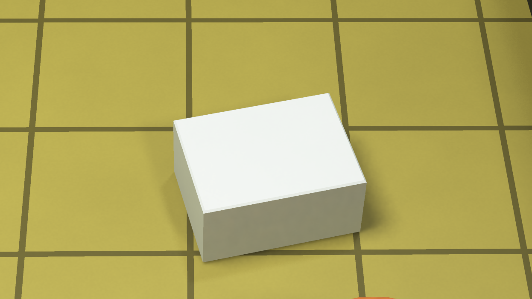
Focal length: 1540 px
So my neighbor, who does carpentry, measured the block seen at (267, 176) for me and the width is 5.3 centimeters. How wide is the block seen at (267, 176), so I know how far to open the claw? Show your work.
Physical size ≈ 5.3 cm (from the question)
So the width is 5.3 cm.
